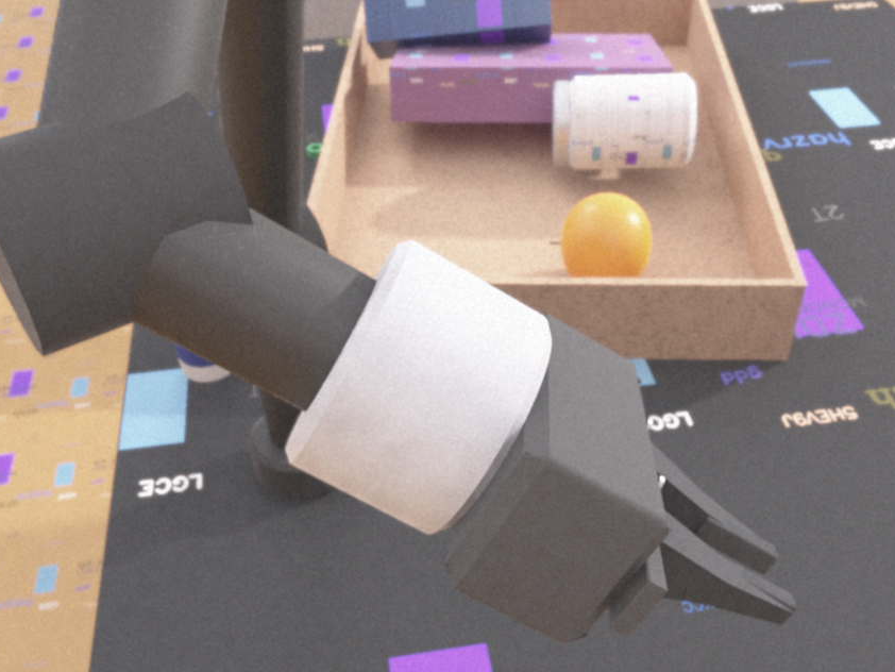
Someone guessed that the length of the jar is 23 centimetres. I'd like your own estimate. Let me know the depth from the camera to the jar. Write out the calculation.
Physical size ≈ 13.1 cm
Opposite edges: (552, 123), (695, 120)
Size in the image = √((695 − 552)² + (123 − 120)²) = 143 px
Focal length ≈ 1000 px
Distance = focal length × physical size ÷ size in the image = 1000 × 13.1 ÷ 143 = 91.6 cm
